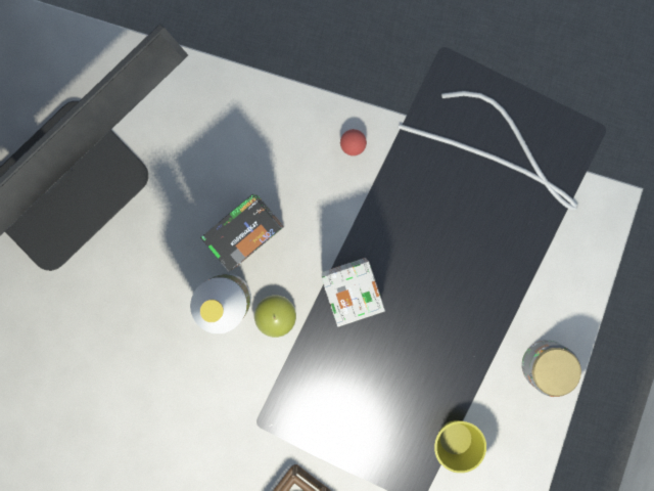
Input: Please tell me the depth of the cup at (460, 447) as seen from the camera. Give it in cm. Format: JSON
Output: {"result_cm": 235}
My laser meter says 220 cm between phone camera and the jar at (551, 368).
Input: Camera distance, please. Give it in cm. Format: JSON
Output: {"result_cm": 220}
